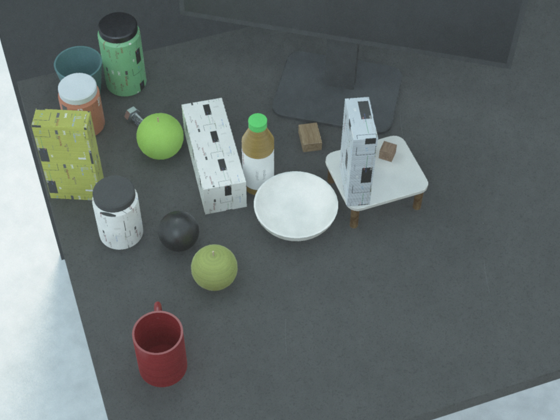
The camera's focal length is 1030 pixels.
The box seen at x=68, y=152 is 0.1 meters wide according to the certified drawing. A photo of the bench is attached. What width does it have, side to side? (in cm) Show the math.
Real size = 10.0 cm (from the question)
No estimate is needed, so the answer is 10.0 cm.
